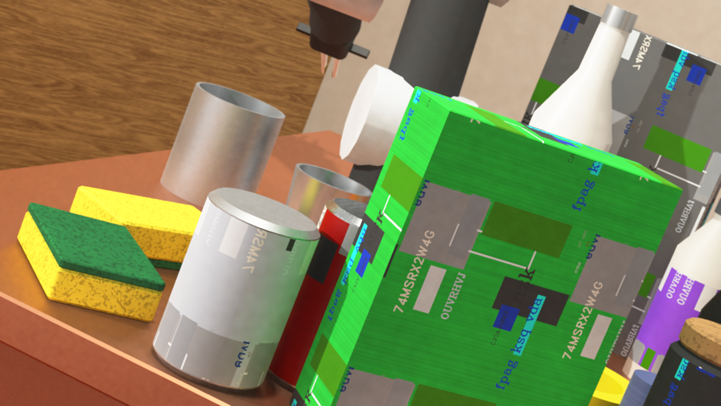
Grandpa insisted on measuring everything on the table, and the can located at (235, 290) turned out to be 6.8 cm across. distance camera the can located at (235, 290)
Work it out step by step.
True span = 6.8 cm (as stated)
Edge pixels: (179, 270), (290, 312)
Apparent span = sqrt((290 - 179)^2 + (312 - 270)^2) = 119 px
Focal length: about 1500 px
Distance from the camera = focal length * true span / apparent span = 1500 * 6.8 / 119 = 85.7 cm
